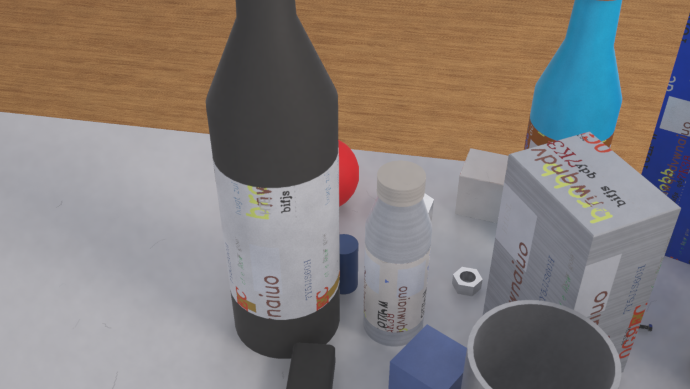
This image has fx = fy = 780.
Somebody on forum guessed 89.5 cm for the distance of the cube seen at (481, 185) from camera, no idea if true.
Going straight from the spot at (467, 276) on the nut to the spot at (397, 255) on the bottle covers 12.1 cm.
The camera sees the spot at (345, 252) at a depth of 56 cm.
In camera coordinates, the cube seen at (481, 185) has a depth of 62.9 cm.
